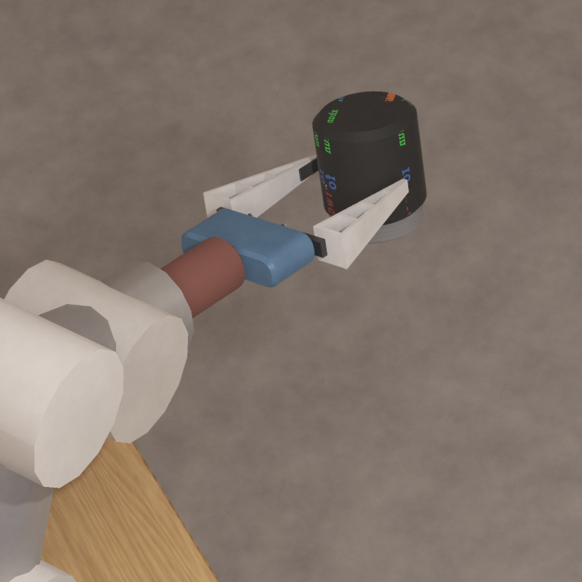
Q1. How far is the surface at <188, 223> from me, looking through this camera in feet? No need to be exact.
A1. 11ft

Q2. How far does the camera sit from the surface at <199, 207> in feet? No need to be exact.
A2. 11ft

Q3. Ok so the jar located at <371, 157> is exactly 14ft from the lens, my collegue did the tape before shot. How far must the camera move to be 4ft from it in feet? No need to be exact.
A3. 10ft

